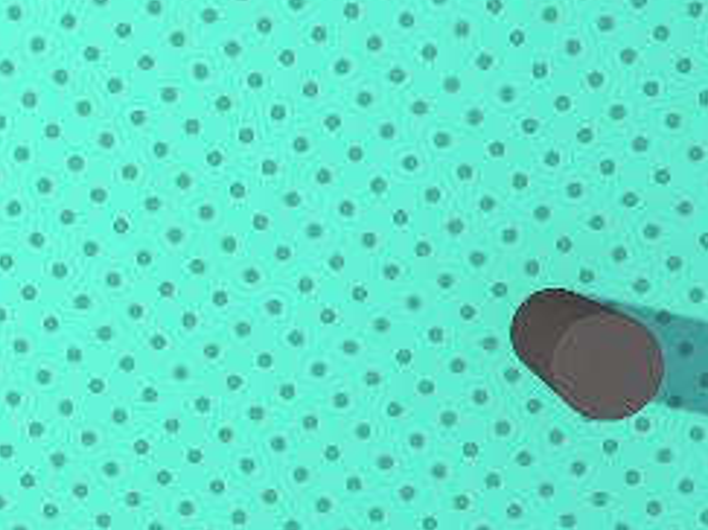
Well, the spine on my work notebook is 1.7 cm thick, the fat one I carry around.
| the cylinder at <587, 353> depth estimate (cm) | 18.8 |
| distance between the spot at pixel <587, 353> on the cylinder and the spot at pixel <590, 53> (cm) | 7.4 |
